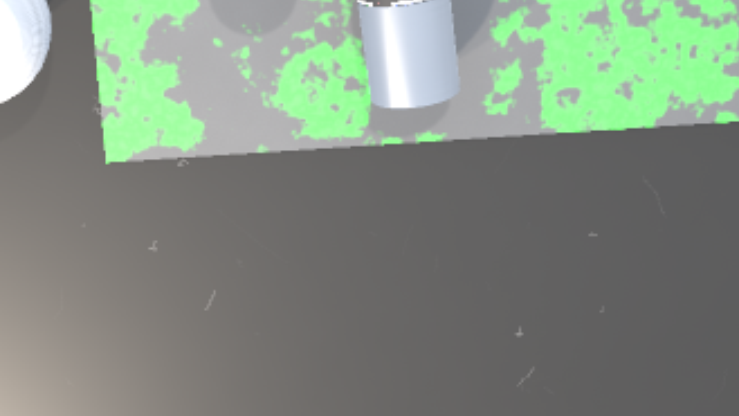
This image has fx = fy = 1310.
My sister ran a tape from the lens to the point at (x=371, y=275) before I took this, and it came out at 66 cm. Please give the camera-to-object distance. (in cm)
66
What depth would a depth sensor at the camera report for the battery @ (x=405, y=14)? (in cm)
56.9
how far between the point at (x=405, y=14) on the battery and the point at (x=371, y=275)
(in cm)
14.8
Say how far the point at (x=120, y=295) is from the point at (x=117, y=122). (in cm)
9.1
